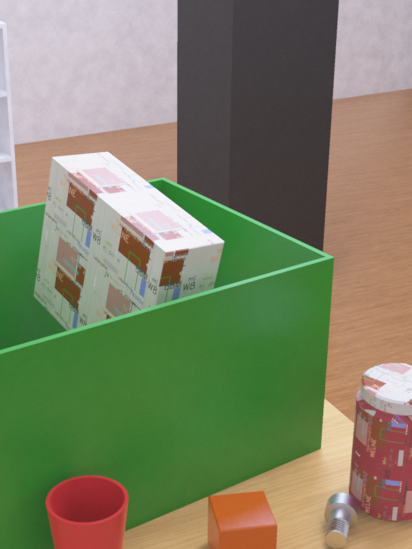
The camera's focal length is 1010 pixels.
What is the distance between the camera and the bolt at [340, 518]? 0.925 meters.
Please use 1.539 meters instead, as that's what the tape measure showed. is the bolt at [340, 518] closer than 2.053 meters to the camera Yep.
